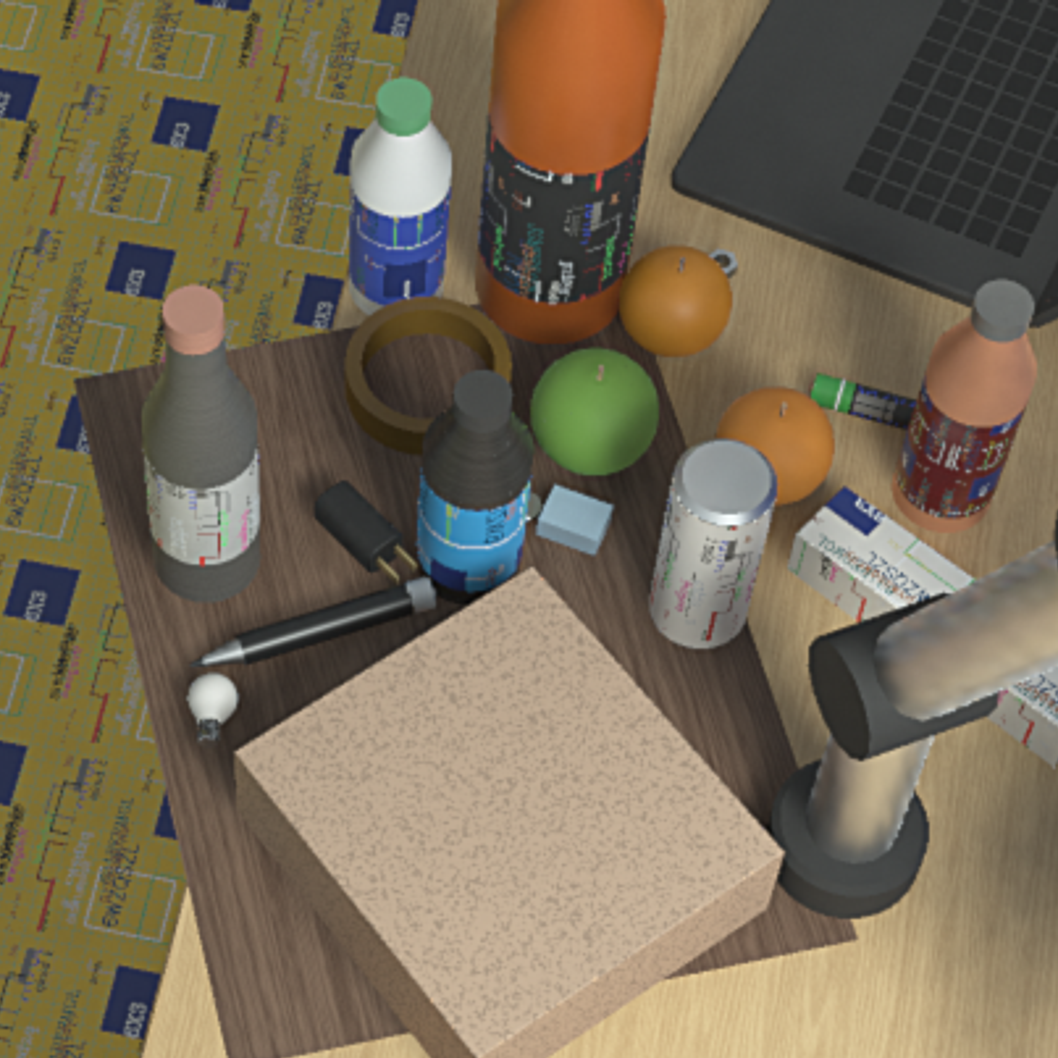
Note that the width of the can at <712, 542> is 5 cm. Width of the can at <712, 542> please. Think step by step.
True span = 5.0 cm (from the question)
No estimate is needed, so the answer is 5.0 cm.
